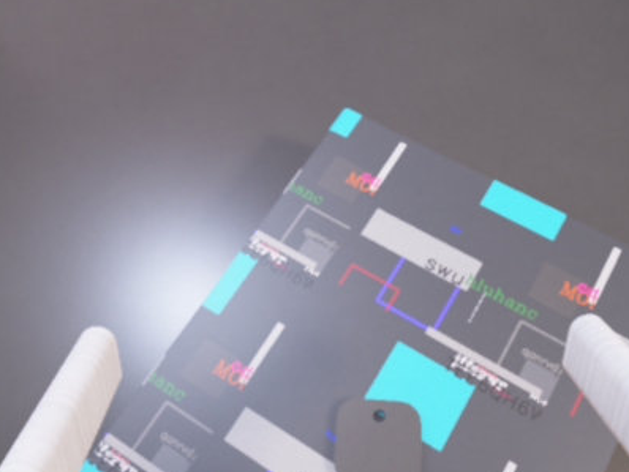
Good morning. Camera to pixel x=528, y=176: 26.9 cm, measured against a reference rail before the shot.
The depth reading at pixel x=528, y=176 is 26.9 cm.
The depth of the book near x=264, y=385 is 19.5 cm.
